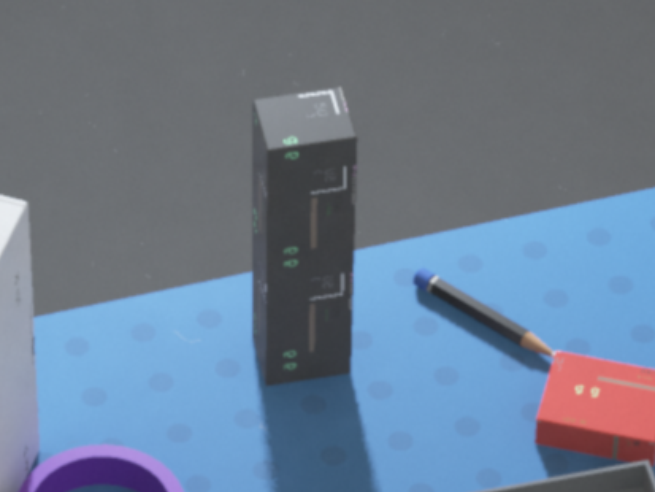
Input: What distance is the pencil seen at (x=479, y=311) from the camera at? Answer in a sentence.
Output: The range from the camera to the pencil seen at (x=479, y=311) is 262 centimeters.
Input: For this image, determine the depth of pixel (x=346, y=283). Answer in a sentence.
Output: Along the camera's viewing axis, pixel (x=346, y=283) is 254 centimeters out.
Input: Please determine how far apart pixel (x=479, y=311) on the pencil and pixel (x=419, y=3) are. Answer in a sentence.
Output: Between pixel (x=479, y=311) on the pencil and pixel (x=419, y=3), the distance is 114 centimeters.
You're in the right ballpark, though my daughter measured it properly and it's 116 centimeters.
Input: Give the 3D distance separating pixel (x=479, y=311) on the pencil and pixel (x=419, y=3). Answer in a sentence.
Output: From pixel (x=479, y=311) on the pencil to pixel (x=419, y=3) it is 116 centimeters.
